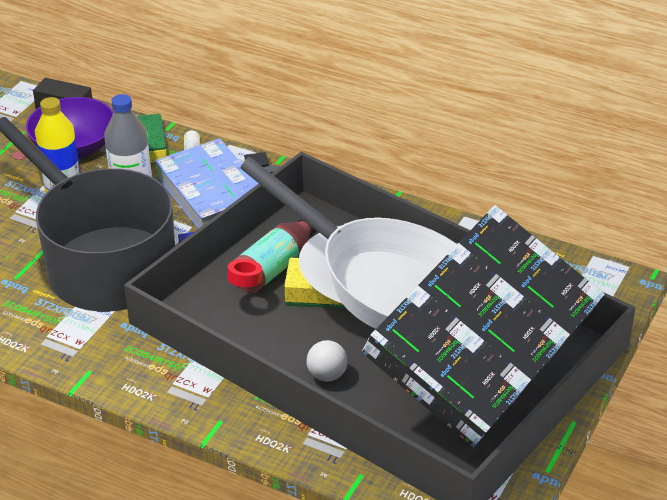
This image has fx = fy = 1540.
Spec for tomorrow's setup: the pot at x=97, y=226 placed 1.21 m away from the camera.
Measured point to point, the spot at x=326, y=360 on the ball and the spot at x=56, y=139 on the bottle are 0.6 m apart.
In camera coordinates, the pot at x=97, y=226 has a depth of 2.4 m.
